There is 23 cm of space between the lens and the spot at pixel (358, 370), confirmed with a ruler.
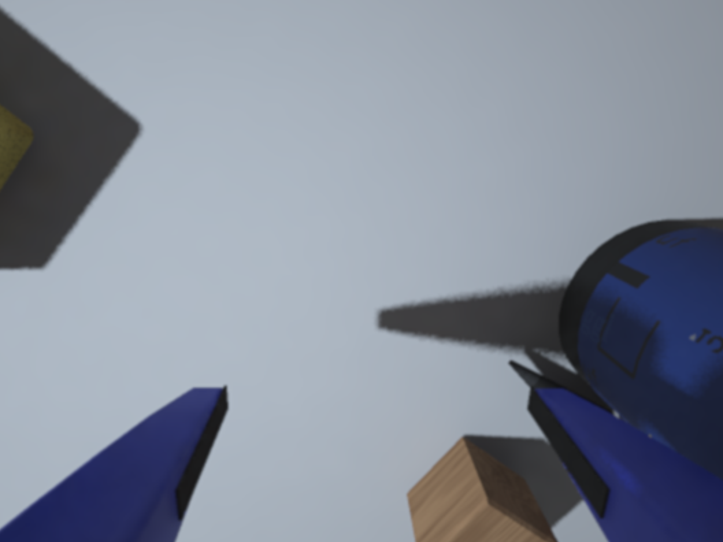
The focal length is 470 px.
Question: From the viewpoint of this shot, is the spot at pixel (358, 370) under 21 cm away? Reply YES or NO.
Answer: NO

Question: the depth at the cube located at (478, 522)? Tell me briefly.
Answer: The camera is 20 cm from the cube located at (478, 522).

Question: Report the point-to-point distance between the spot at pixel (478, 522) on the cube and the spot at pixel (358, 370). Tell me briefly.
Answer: Straight line: 9 cm.

